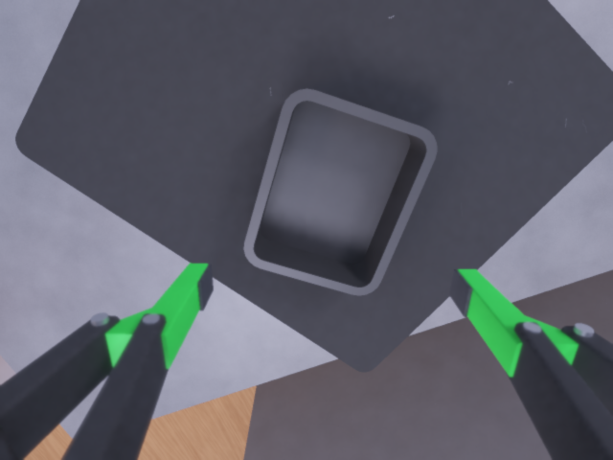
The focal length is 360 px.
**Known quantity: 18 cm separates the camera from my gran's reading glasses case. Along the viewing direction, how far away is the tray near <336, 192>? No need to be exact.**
29 cm

